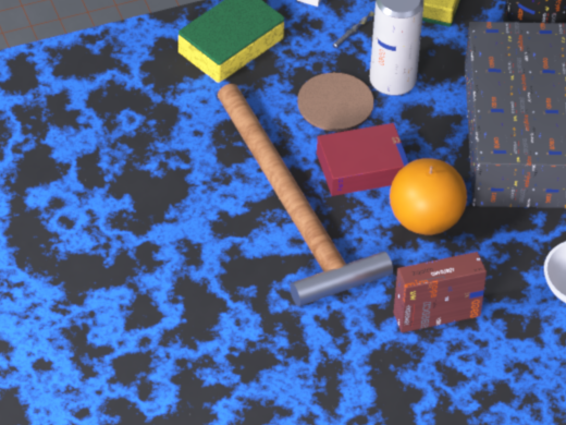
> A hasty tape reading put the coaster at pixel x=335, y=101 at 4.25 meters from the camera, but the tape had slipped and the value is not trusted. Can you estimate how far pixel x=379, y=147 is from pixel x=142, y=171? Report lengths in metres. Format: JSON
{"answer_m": 0.26}
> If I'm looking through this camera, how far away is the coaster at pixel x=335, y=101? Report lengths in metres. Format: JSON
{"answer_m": 3.66}
